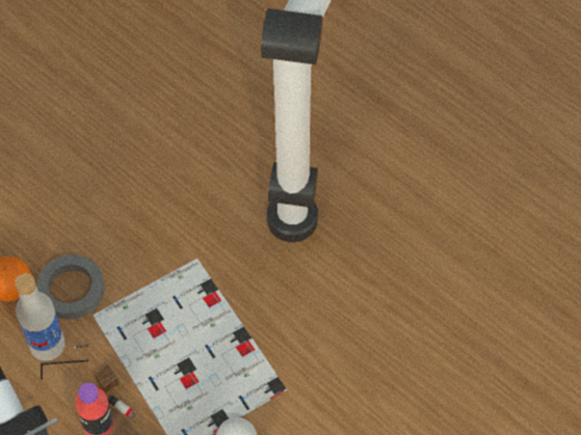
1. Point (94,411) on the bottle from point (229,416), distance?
0.23 m.
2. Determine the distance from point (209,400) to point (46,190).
0.52 m.
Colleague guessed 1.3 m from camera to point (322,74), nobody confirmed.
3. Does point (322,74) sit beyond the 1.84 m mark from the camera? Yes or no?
Yes.
